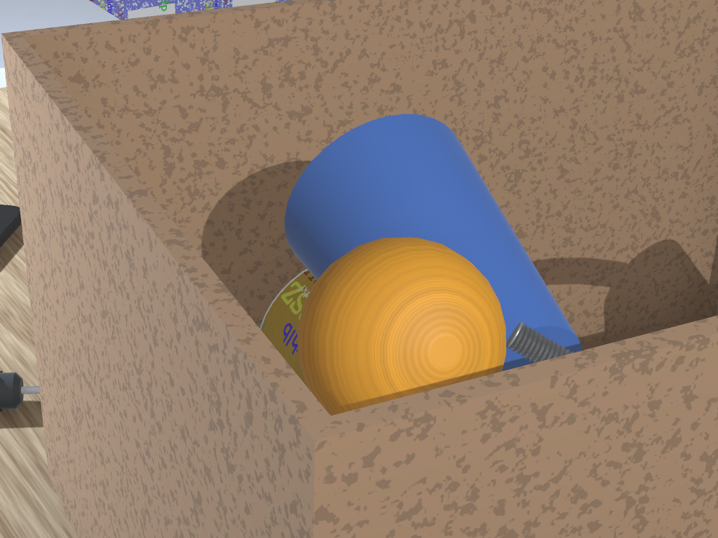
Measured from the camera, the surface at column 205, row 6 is 377 cm away.
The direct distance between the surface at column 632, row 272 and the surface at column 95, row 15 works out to 156 cm.
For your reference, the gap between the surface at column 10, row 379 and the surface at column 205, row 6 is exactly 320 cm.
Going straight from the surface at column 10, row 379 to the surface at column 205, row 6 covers 320 cm.
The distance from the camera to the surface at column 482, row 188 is 49 cm.
